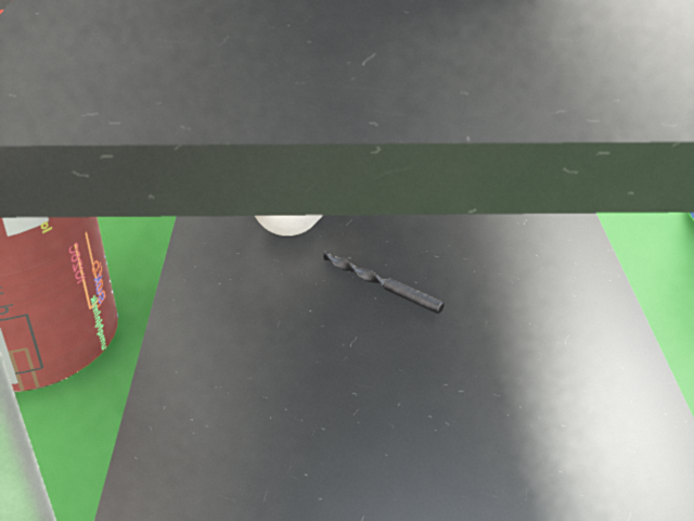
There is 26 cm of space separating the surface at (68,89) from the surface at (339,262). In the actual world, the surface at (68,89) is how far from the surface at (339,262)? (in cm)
It's 26 cm.
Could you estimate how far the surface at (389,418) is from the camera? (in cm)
35.6 cm from the camera.
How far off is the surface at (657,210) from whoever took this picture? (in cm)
18 cm.
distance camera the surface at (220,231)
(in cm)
Depth: 47 cm.
